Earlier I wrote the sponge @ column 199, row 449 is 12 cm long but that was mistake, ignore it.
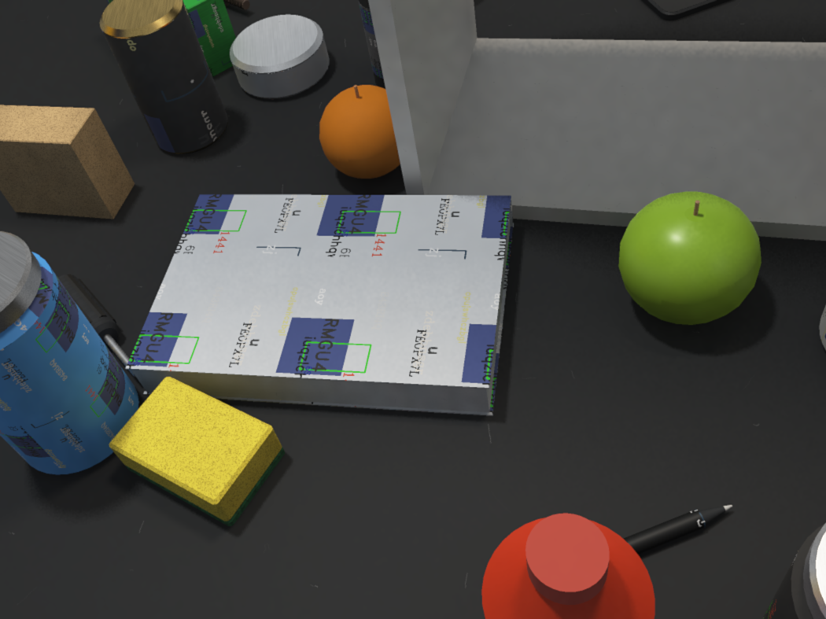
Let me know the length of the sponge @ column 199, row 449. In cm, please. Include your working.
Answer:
Depth ≈ 51.1 cm
Edge pixels: (136, 411), (263, 483)
Size in the image = √((263 - 136)² + (483 - 411)²) = 146 px
Focal length ≈ 850 px
Real size = depth × size in the image / focal length = 51.1 × 146 / 850 = 8.8 cm
